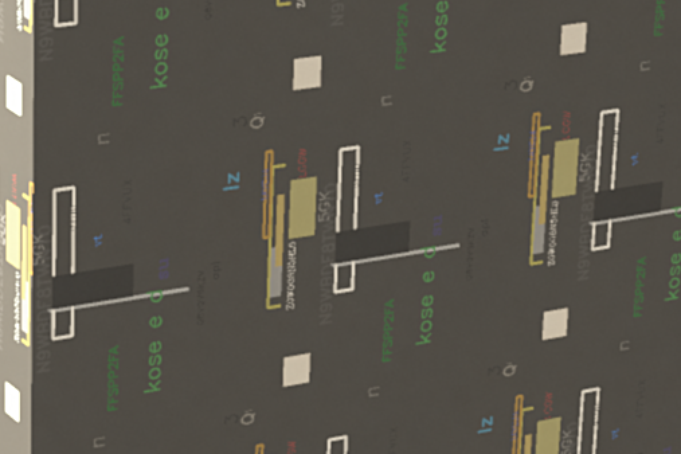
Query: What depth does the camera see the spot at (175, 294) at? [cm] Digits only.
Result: 70.8
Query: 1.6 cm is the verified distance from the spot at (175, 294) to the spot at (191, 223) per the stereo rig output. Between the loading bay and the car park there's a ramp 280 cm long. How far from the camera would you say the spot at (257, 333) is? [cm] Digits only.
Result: 73.9
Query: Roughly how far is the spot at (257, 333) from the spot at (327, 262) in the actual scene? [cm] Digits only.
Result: 2.2
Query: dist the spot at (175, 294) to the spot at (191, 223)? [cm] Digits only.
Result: 1.6
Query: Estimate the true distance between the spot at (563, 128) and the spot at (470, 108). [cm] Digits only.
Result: 2.6
